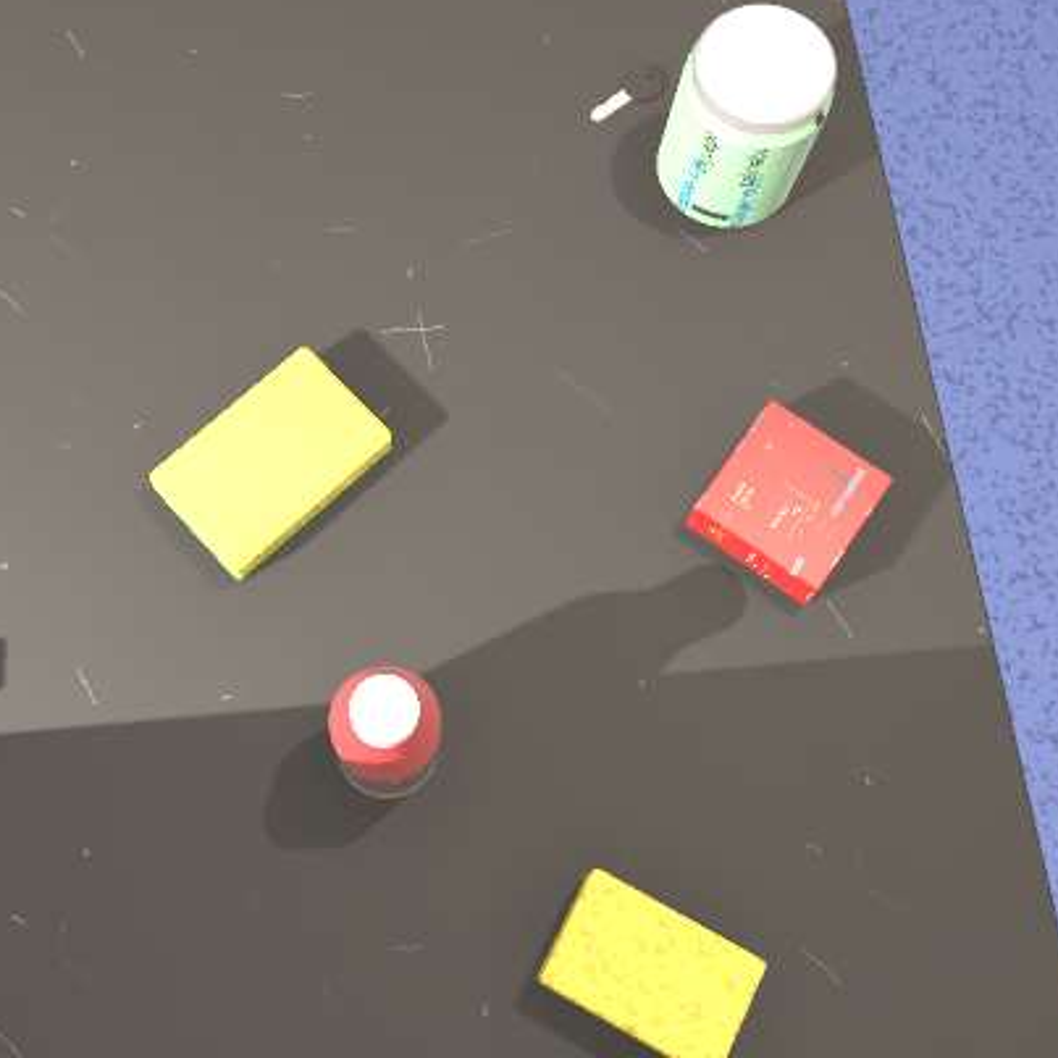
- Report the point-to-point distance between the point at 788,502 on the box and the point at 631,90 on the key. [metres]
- 0.27 m.
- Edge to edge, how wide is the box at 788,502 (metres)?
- 0.073 m.
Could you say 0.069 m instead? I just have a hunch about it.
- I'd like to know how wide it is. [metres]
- 0.073 m.
